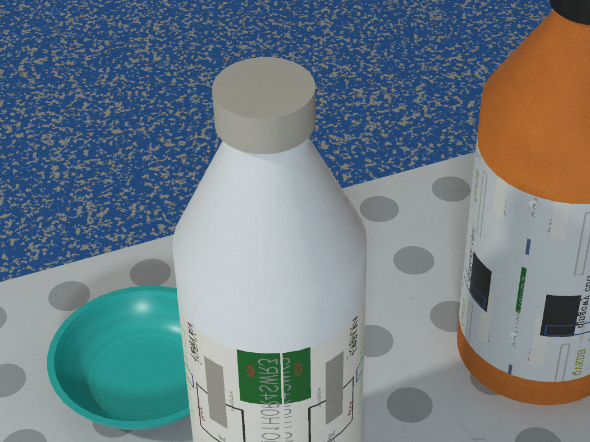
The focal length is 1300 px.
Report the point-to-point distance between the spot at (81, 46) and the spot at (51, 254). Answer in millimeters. 526
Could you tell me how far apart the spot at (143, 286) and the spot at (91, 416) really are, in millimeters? 75
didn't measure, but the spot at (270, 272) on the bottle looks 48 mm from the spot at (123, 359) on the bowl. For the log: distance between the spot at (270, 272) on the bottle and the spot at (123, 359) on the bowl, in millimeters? 188
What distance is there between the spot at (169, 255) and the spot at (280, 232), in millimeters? 234
